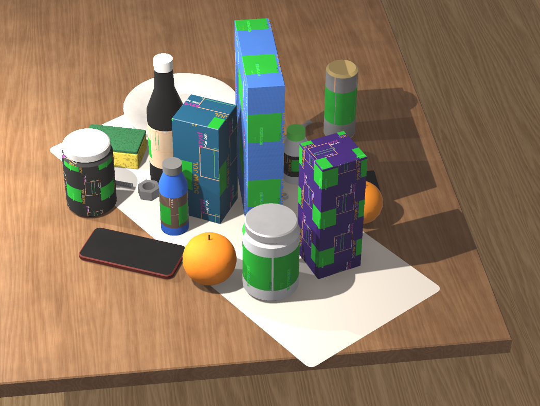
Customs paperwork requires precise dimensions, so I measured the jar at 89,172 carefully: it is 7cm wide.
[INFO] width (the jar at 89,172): 7cm.
